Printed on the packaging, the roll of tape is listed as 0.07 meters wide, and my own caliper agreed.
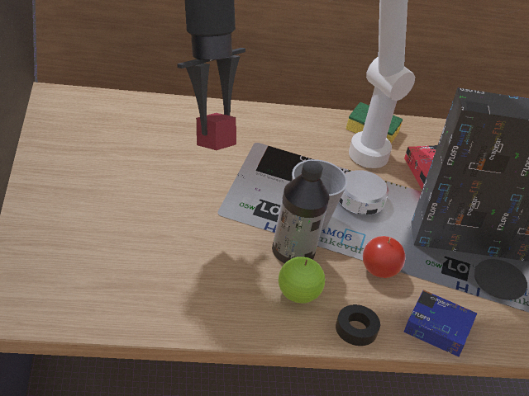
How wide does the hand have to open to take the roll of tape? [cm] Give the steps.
Physical span ≈ 7.0 cm (your figure)
There's nothing to calculate: the width is 7.0 cm.
